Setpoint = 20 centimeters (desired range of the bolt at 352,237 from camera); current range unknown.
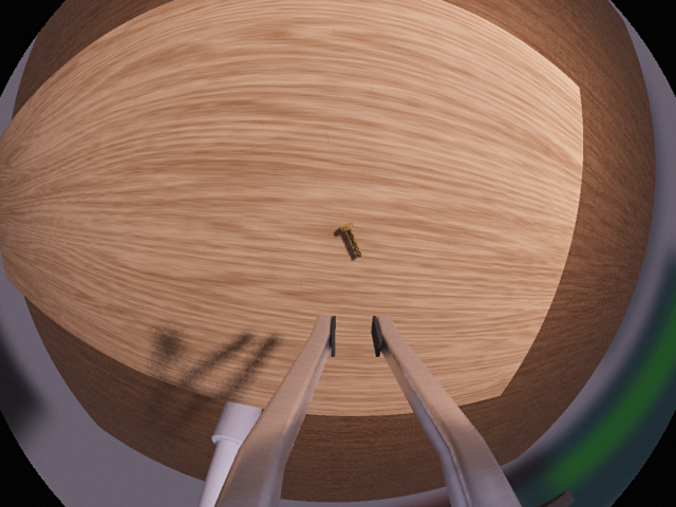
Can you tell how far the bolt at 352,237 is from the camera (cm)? 21.7
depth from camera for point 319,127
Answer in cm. 19.3
